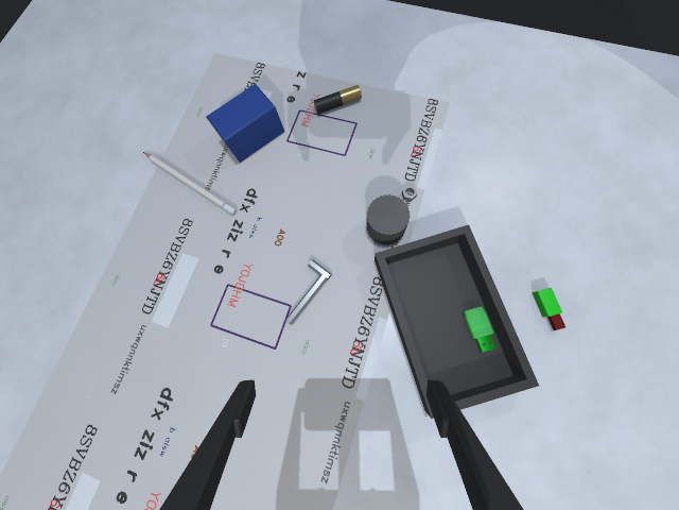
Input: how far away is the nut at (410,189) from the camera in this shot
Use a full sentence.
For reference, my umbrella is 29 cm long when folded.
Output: The camera sees the nut at (410,189) at a depth of 30 cm.
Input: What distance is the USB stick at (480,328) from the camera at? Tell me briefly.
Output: The USB stick at (480,328) sits 26 cm from the camera.
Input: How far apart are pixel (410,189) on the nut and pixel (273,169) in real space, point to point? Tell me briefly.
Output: Pixel (410,189) on the nut and pixel (273,169) are 14 cm apart.
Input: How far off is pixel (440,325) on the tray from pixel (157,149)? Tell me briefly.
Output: Straight-line distance, pixel (440,325) on the tray to pixel (157,149): 35 cm.
